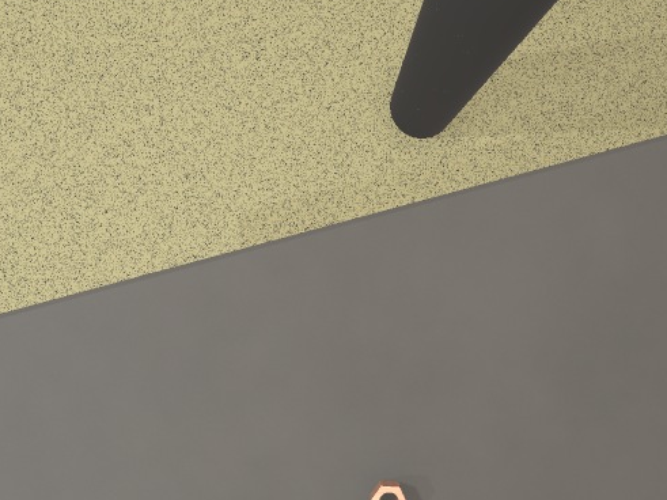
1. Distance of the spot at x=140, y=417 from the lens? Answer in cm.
Roughly 27.1cm
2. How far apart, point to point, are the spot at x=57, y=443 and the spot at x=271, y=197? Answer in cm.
Roughly 68.8cm
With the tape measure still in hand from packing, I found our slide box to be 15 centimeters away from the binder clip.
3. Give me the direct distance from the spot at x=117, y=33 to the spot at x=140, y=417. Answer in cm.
Roughly 79.5cm
